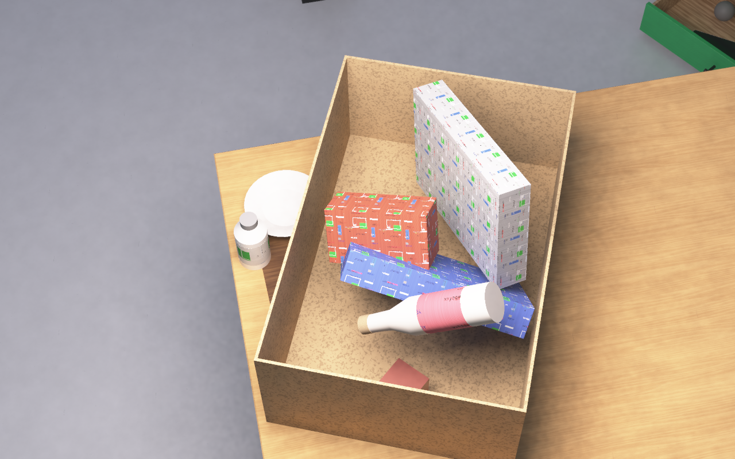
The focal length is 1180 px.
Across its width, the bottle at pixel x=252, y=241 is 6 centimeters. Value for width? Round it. 6 centimeters
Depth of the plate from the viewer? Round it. about 233 centimeters
